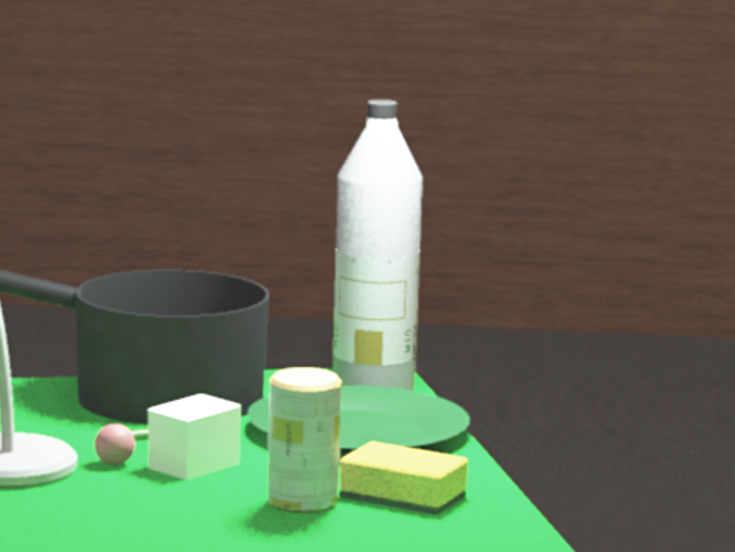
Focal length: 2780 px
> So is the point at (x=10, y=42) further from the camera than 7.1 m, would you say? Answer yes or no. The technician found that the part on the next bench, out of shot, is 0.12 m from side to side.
no
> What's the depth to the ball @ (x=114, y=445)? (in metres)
2.66 m
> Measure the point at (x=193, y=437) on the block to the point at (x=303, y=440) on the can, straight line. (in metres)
0.15 m
